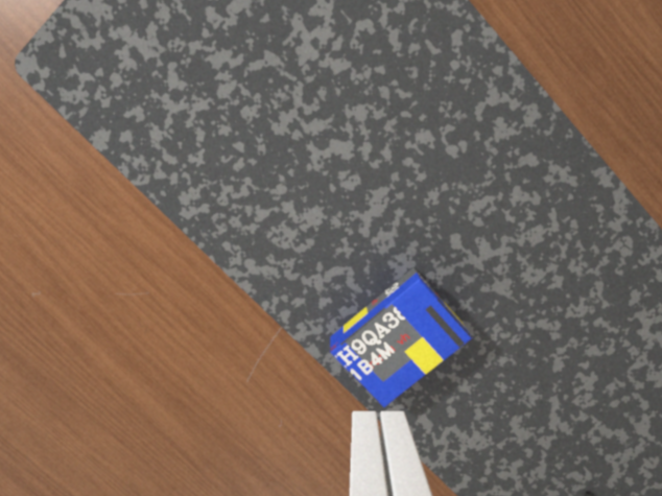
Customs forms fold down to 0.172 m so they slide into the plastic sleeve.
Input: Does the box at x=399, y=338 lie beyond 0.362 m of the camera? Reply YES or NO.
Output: NO
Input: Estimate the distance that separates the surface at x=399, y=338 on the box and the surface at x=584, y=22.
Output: about 0.202 m
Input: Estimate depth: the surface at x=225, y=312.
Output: about 0.327 m
